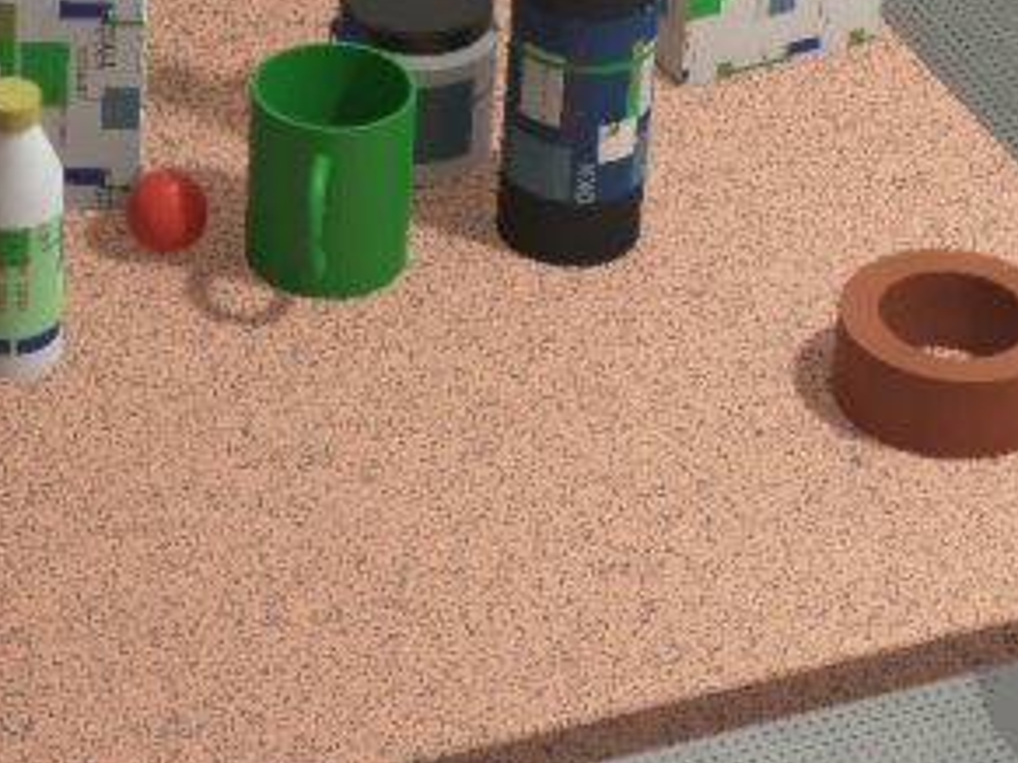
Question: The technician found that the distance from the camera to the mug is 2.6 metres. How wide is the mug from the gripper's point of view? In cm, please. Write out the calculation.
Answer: Distance from the camera ≈ 260.0 cm, as given
Opposite edges: (250, 168), (411, 174)
Size in pixels = √((411 − 250)² + (174 − 168)²) = 161 px
Focal length ≈ 5180 px
Actual size = distance from the camera × size in pixels / focal length = 260.0 × 161 / 5180 = 8.1 cm
